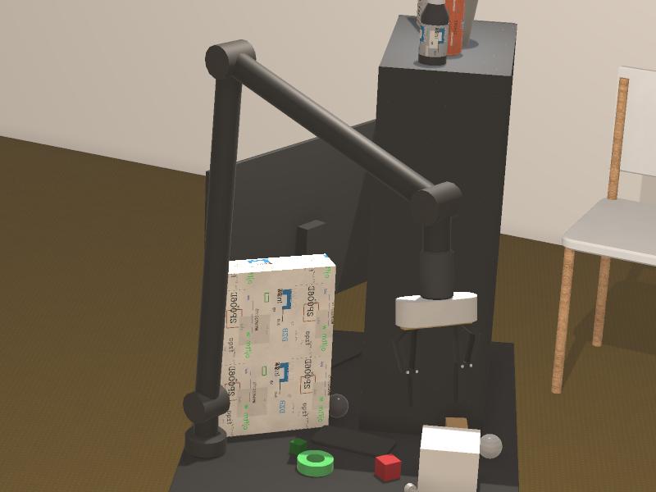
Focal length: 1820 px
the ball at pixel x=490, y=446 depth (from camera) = 3.16 metres.
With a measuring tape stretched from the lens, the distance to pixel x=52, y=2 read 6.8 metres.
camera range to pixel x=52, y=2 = 6.8 metres.
